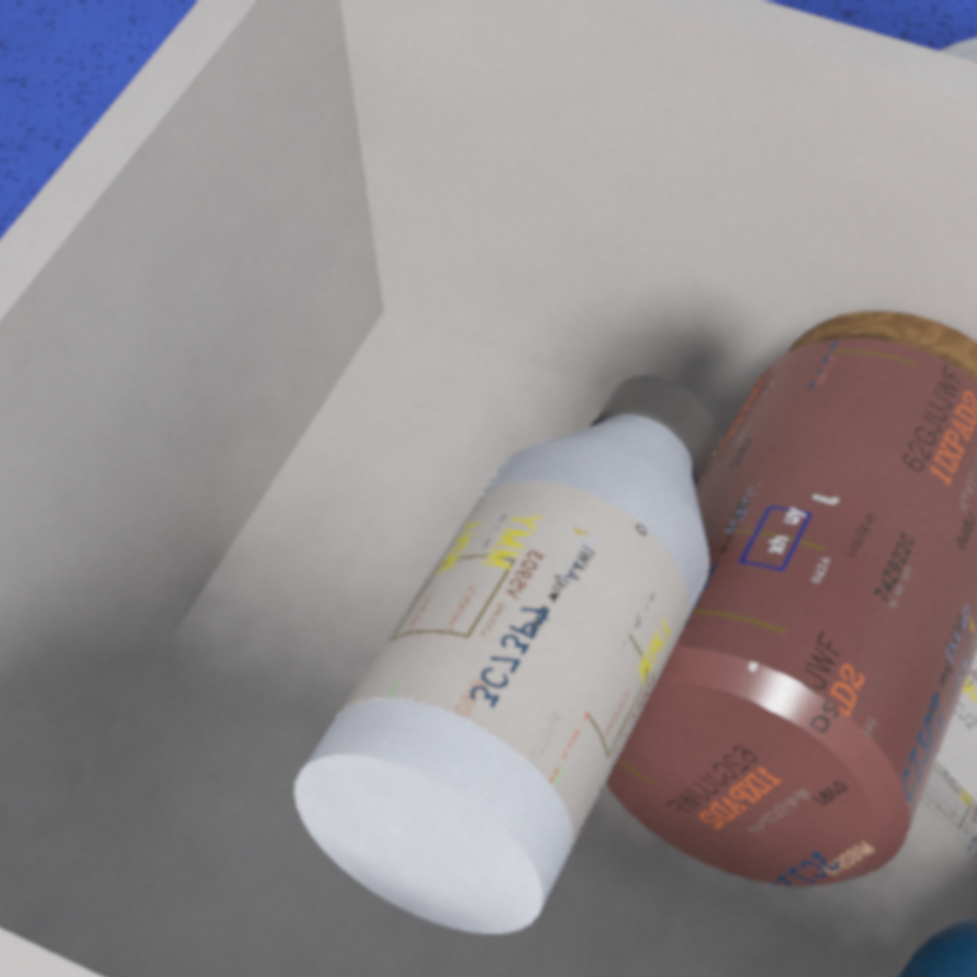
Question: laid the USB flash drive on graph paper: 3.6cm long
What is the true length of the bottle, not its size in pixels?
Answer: 14.2cm.

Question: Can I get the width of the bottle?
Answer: 5.3cm.

